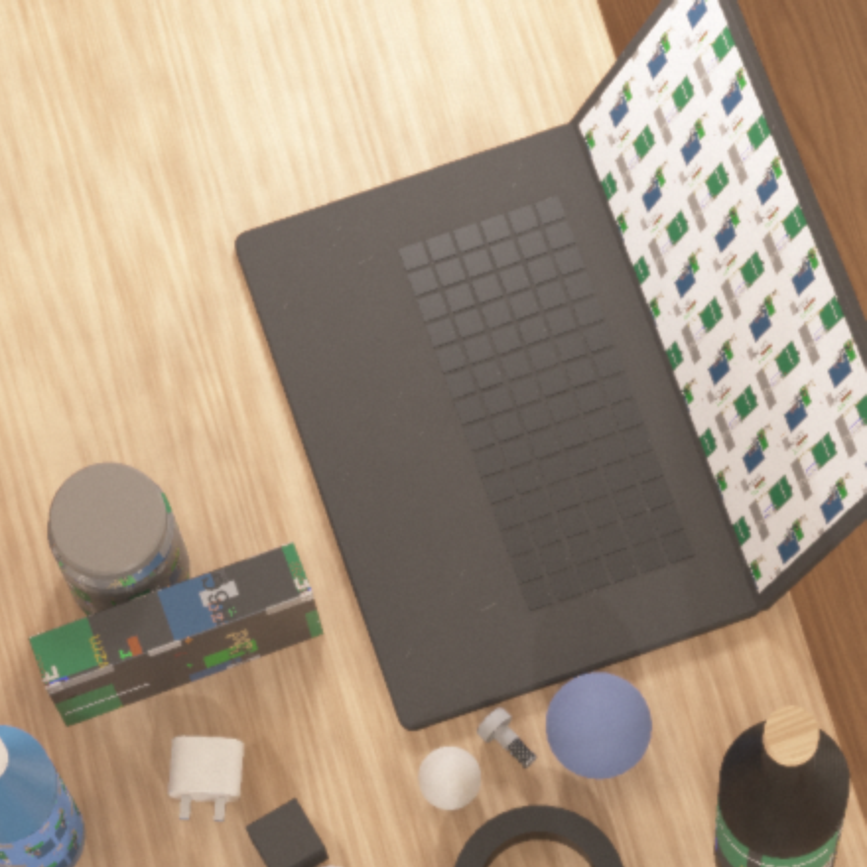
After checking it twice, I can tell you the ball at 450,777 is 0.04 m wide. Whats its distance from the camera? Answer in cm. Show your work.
Actual span = 4.0 cm, as given
Endpoints: (418, 778), (479, 778)
Span in the image = 479 - 418 = 61 px
Focal length ~ 3980 px
Distance from the camera = focal length * actual span / span in the image = 3980 * 4.0 / 61 = 261.0 cm
